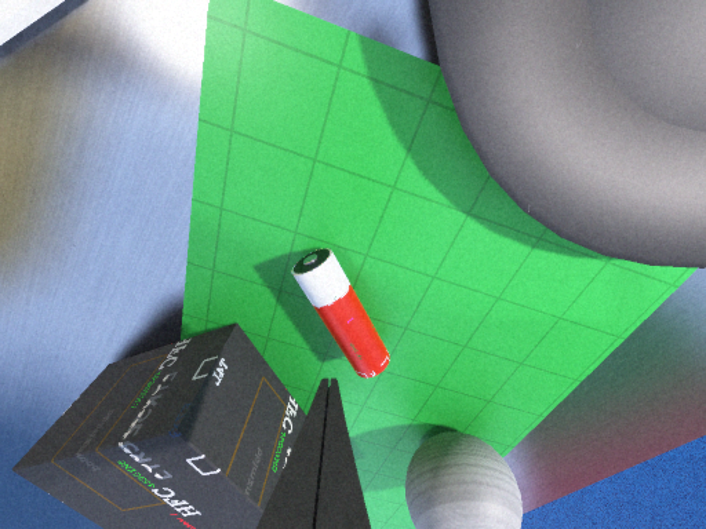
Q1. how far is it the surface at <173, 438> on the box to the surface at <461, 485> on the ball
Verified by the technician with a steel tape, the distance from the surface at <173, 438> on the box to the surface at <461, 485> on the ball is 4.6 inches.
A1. Straight line: 4.6 inches.

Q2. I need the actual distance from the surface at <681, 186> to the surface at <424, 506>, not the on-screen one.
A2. It comes to 6.1 inches.

